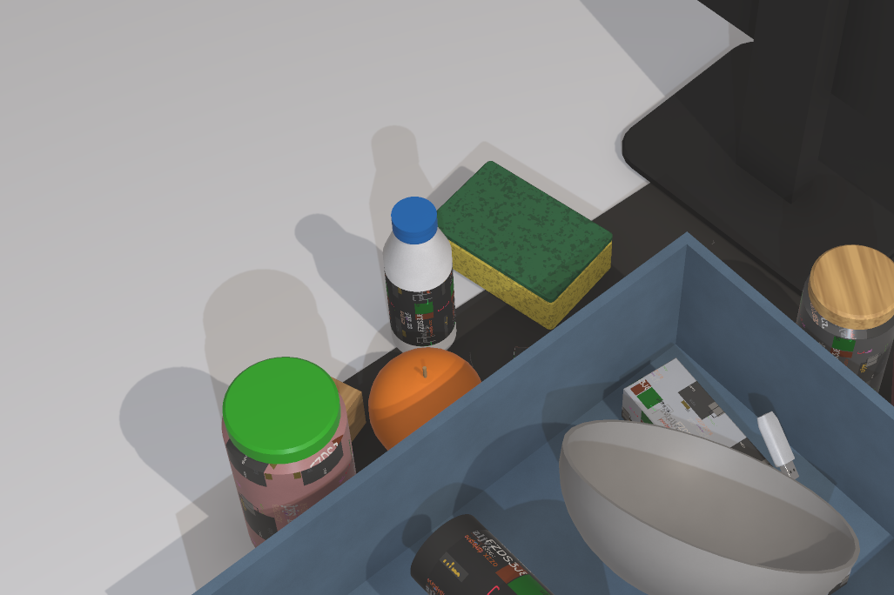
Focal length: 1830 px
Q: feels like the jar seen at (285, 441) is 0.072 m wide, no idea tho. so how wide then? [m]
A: 0.073 m
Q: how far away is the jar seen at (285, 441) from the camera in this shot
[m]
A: 1.083 m
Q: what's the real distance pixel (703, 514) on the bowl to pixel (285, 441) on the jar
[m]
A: 0.278 m
